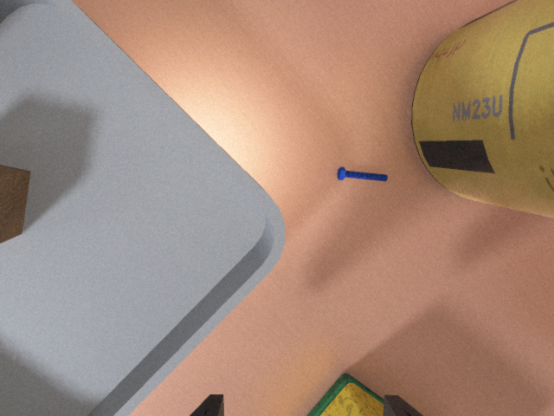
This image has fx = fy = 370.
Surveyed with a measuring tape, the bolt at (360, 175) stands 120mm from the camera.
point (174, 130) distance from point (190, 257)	39mm
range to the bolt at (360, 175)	120mm
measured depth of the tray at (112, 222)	112mm
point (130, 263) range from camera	114mm
